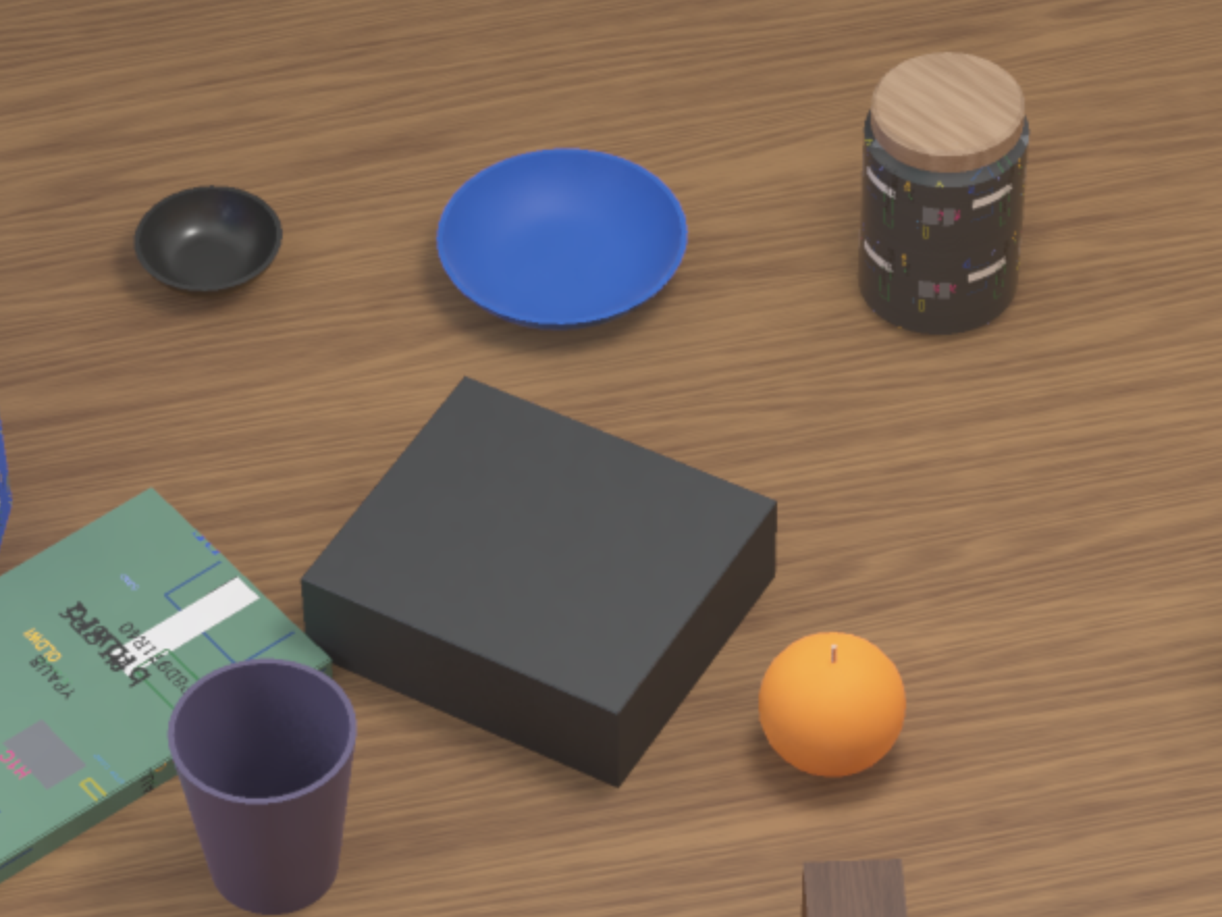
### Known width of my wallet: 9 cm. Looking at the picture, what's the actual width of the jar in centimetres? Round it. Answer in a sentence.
It measures about 8 cm.

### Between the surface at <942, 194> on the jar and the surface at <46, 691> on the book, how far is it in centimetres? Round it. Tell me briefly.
50 cm or so.

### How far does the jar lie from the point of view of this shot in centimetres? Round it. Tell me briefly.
Depth: 245 cm.

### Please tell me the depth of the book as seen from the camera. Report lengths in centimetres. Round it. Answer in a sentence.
Its depth is about 242 cm.

